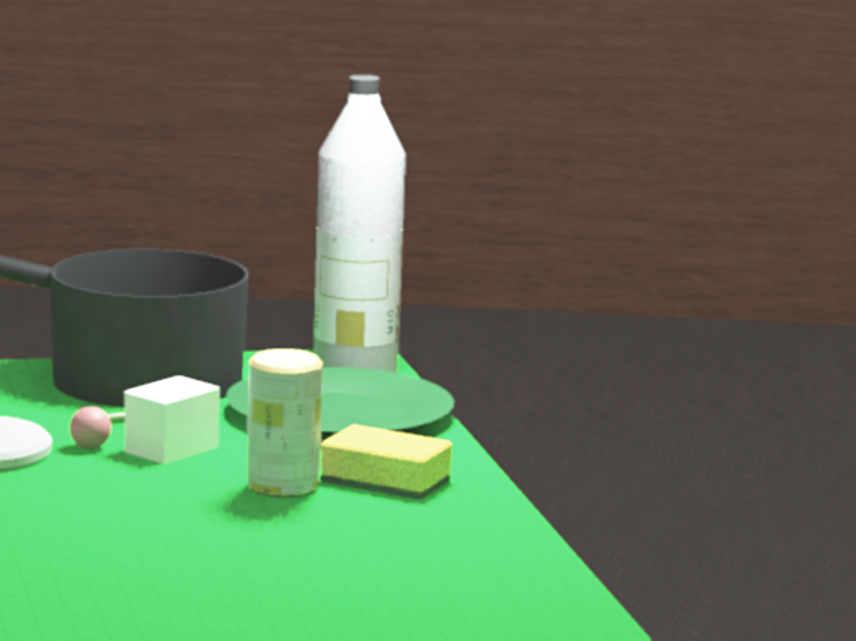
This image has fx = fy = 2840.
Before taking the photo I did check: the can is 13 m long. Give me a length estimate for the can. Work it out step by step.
13 m can't be right, so I'll go by the picture.
Depth ≈ 255.3 cm
Endpoints: (282, 497), (286, 350)
Apparent size = √((286 − 282)² + (497 − 350)²) = 147 px
True size = depth × apparent size ÷ focal length = 255.3 × 147 ÷ 2840 = 13.2 cm
